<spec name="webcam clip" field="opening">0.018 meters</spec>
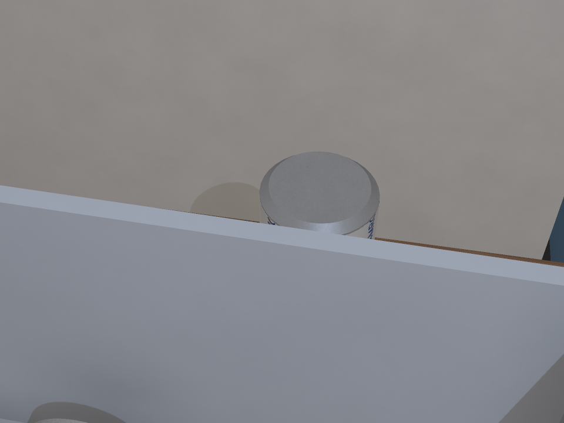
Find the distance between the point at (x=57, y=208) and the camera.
0.312 meters

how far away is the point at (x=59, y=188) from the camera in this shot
0.86 meters

